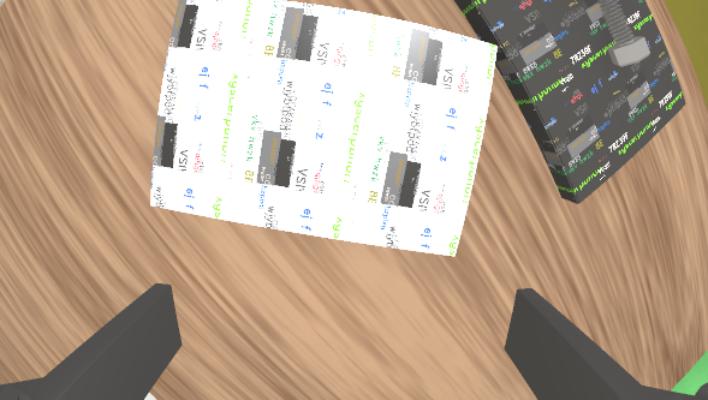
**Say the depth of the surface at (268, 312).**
Roughly 22.9 cm.

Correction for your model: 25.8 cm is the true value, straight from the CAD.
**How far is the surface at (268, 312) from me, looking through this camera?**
I'll go with the given 25.8 cm.

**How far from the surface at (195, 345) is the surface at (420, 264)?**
Straight line: 19.2 cm.

